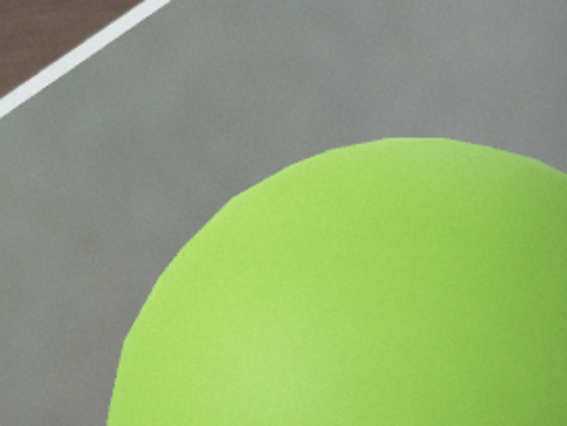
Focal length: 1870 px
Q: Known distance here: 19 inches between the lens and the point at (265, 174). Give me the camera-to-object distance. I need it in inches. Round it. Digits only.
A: 19
